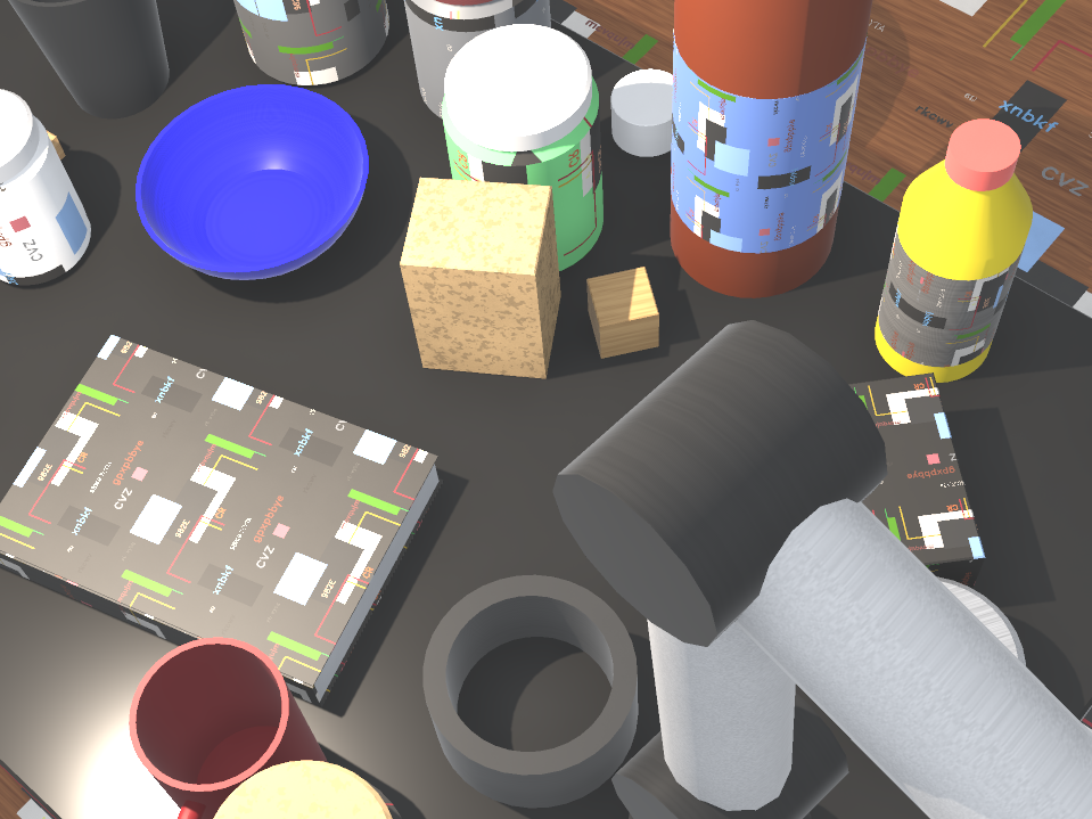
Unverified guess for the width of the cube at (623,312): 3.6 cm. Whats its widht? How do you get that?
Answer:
Distance ≈ 83.3 cm
Opposite edges: (591, 319), (655, 305)
Size in pixels = √((655 − 591)² + (319 − 305)²) = 66 px
Focal length ≈ 1610 px
Physical size = distance × size in pixels / focal length = 83.3 × 66 / 1610 = 3.4 cm
